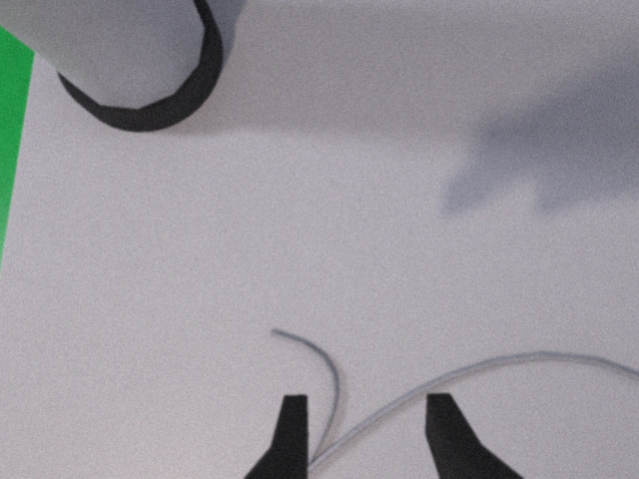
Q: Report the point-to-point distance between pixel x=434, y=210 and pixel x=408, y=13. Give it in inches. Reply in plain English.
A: The segment joining pixel x=434, y=210 and pixel x=408, y=13 has a length of 4.5 inches.
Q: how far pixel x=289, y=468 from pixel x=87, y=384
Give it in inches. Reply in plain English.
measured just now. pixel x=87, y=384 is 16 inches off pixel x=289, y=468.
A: The 3D distance between pixel x=289, y=468 and pixel x=87, y=384 comes to 16 inches.
